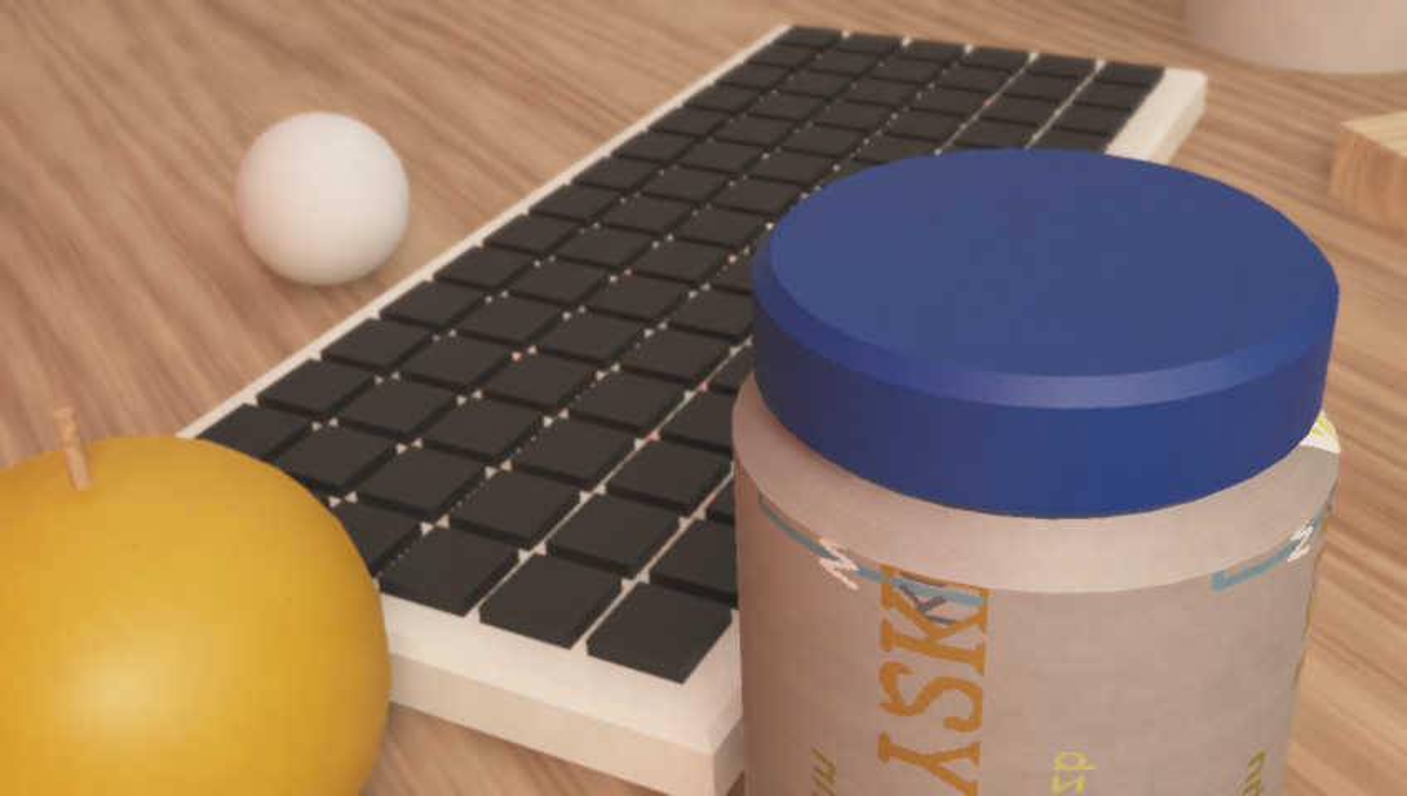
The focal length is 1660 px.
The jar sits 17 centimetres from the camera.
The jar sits 17 centimetres from the camera.
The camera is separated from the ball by 41.9 centimetres.
